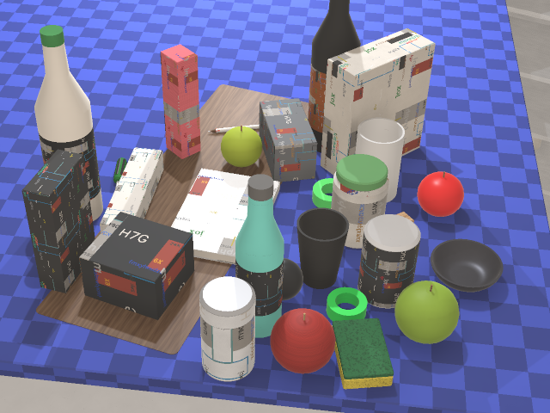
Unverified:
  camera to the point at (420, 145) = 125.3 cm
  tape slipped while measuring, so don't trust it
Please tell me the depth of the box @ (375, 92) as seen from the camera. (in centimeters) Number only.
134.3
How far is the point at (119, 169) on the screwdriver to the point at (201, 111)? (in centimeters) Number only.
22.9
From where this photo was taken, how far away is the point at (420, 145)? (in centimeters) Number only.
150.4
